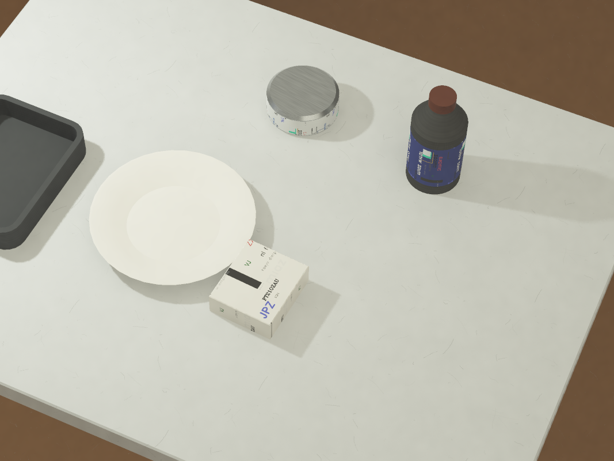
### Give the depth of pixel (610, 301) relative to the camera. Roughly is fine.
2.7 m

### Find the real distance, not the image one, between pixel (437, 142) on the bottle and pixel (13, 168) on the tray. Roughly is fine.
0.5 m

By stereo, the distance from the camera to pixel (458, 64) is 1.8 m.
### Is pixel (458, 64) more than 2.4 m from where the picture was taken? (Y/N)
N

